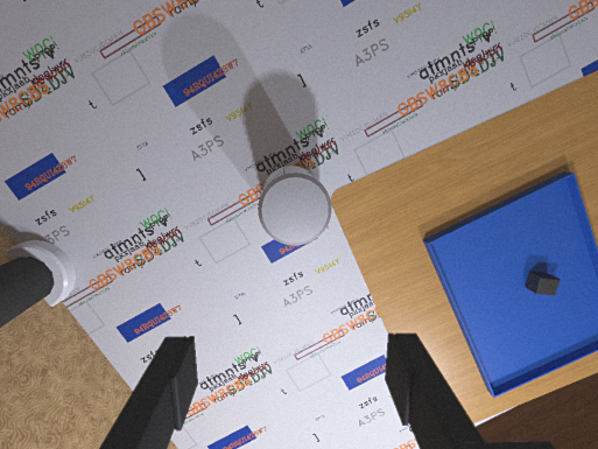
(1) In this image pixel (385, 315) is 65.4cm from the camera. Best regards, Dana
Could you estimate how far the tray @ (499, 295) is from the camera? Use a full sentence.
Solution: The camera sees the tray @ (499, 295) at a depth of 65.3cm.
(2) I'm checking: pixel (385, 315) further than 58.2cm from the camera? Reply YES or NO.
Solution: YES.
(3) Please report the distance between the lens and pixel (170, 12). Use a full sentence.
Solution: Measured from the camera, pixel (170, 12) is 51.4cm away.
